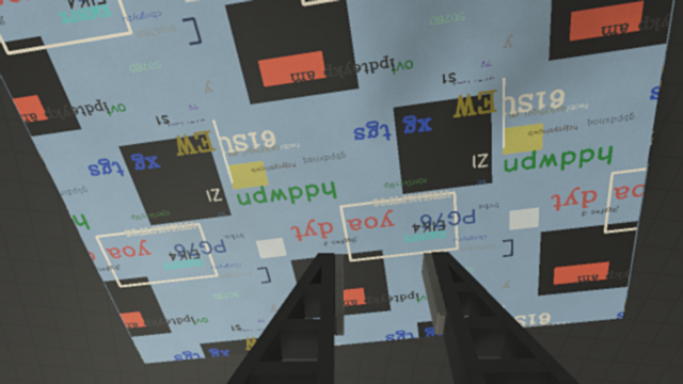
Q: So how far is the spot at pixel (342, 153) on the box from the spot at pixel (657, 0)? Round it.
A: ~9 centimetres
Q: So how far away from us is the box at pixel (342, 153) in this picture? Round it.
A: ~14 centimetres
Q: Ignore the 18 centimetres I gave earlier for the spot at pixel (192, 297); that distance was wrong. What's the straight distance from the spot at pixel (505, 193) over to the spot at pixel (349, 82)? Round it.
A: ~6 centimetres
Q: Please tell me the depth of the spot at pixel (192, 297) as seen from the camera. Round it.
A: ~17 centimetres
